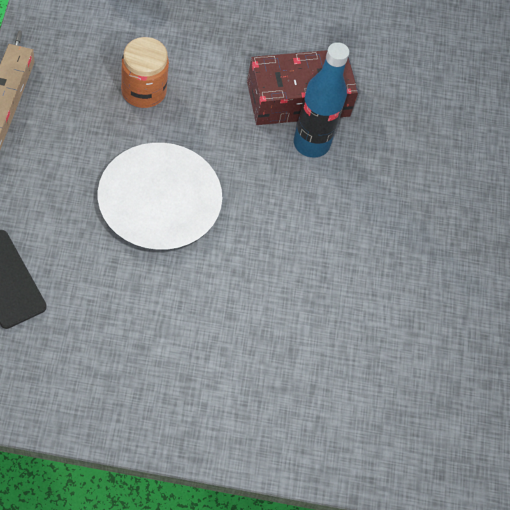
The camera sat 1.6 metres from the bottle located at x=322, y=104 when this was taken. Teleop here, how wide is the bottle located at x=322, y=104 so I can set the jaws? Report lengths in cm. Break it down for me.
Distance from the camera = 160.0 cm, as given
Endpoints: (305, 94), (343, 105)
Apparent size = sqrt((343 - 305)^2 + (105 - 94)^2) = 40 px
Focal length ≈ 1110 px
Real size = distance from the camera * apparent size / focal length = 160.0 * 40 / 1110 = 5.8 cm
